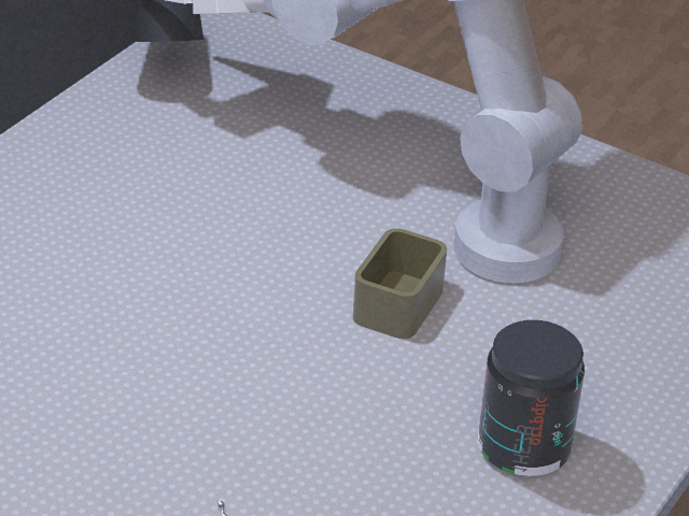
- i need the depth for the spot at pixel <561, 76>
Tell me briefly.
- The distance between the lens and the spot at pixel <561, 76> is 11.7 ft.
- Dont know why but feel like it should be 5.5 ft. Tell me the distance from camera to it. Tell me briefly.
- The distance between the lens and the spot at pixel <561, 76> is 11.7 ft.
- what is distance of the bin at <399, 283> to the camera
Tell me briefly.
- The camera sees the bin at <399, 283> at a depth of 6 ft.
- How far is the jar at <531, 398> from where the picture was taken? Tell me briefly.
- The range from the camera to the jar at <531, 398> is 5.2 ft.
